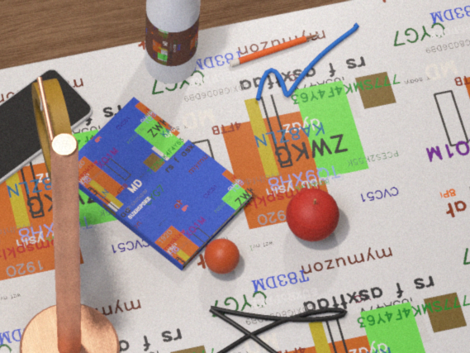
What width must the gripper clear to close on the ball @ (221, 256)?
Around 0.04 meters across.
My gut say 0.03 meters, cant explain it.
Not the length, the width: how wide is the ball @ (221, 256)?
The ball @ (221, 256): about 0.04 meters.
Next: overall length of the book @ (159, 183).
My estimate is 0.18 meters.
